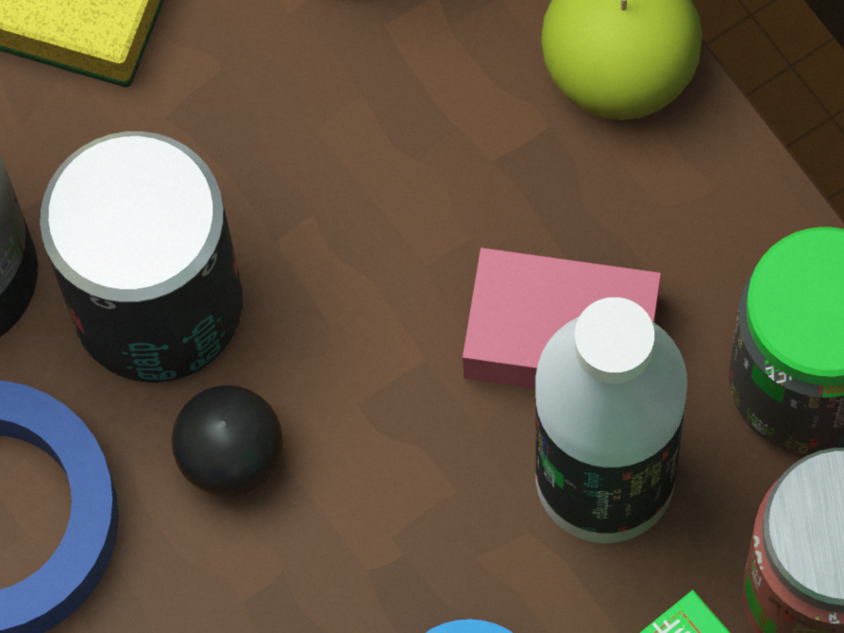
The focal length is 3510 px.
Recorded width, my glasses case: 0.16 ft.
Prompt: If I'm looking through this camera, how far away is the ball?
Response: 4.8 ft

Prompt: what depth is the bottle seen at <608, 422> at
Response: 4.4 ft

